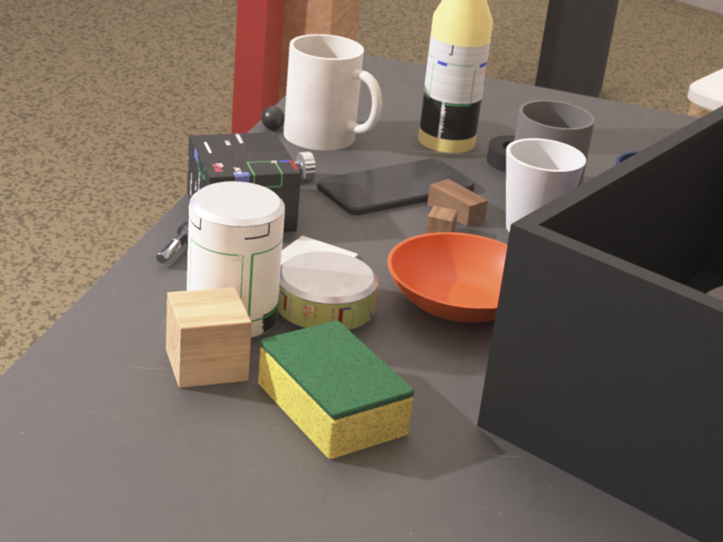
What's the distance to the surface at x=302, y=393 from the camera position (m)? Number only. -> 0.911
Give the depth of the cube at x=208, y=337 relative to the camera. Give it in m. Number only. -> 0.944
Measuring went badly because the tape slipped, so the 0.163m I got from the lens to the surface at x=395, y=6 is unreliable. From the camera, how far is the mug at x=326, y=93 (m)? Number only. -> 1.338
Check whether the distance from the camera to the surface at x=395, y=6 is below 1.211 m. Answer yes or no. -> No.
